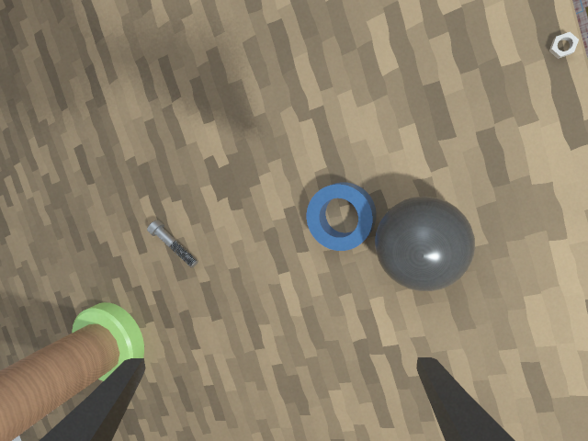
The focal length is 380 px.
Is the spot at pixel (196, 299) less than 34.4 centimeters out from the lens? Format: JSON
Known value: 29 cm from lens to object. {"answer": true}
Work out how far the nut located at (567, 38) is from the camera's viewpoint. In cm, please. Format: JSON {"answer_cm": 18}
